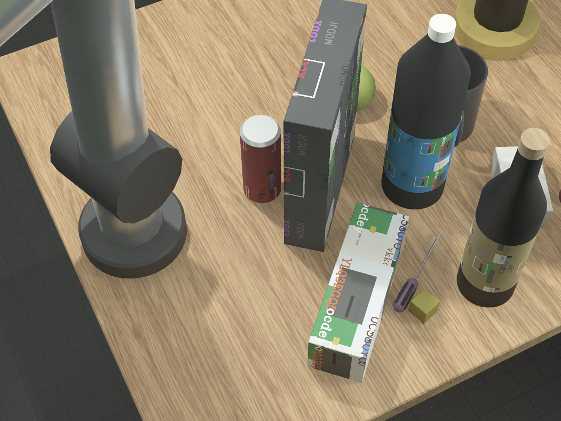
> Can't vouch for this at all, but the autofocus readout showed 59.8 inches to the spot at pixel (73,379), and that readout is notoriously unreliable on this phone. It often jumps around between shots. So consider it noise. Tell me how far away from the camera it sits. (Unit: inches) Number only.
77.9
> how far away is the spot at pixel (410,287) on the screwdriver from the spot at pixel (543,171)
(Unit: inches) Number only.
9.9
